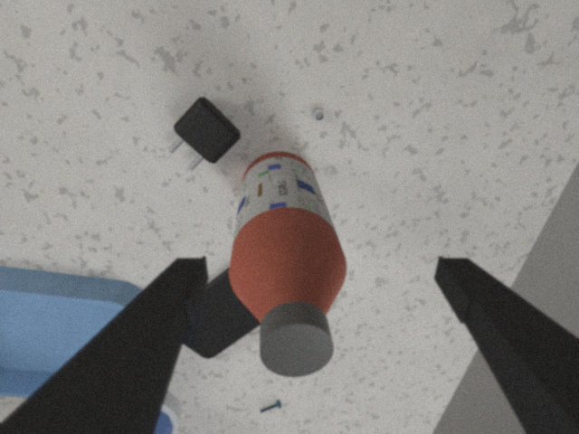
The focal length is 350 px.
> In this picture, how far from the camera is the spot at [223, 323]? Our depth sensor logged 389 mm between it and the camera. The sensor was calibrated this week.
389 mm
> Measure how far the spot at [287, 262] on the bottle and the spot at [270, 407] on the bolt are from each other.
368 mm
